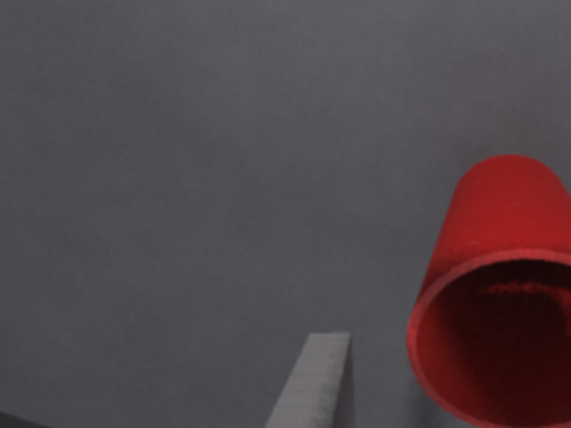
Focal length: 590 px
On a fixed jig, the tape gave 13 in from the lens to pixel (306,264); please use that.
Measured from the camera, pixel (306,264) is 13 in away.
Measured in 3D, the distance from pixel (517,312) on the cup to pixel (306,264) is 4.7 in.
